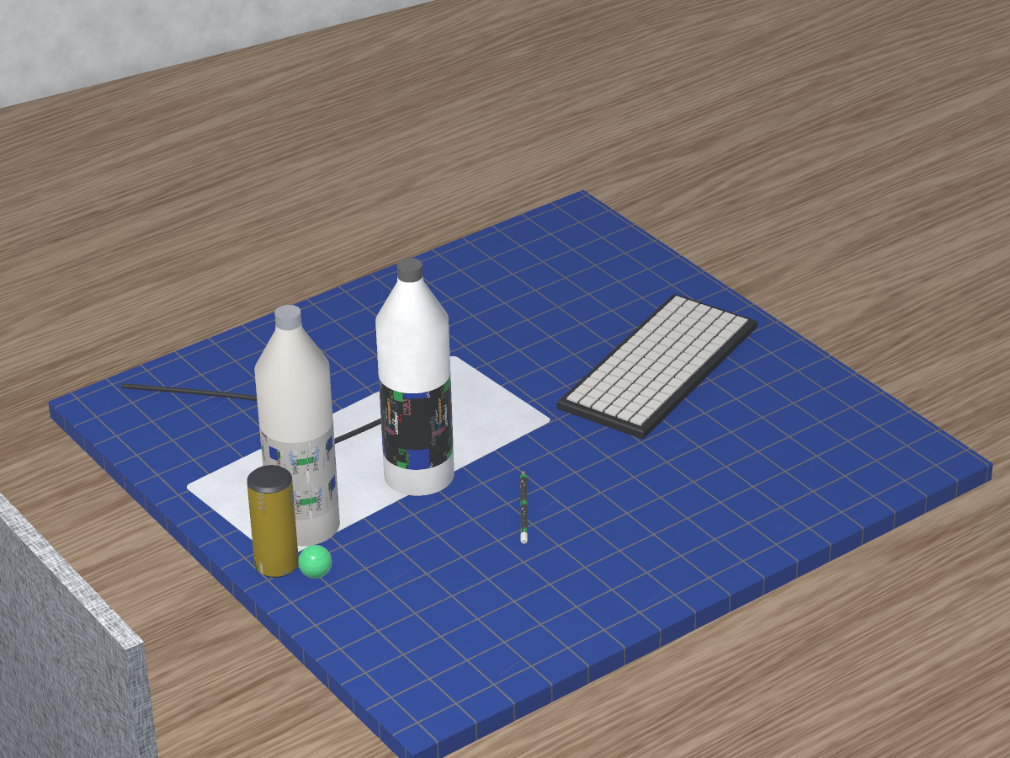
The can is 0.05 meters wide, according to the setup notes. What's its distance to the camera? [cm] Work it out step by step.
True size = 5.0 cm (from the question)
Edges: (251, 523), (295, 519)
Size in the image = √((295 - 251)² + (523 - 519)²) = 44 px
Focal length ≈ 2680 px
Distance = focal length × true size / size in the image = 2680 × 5.0 / 44 = 304.5 cm
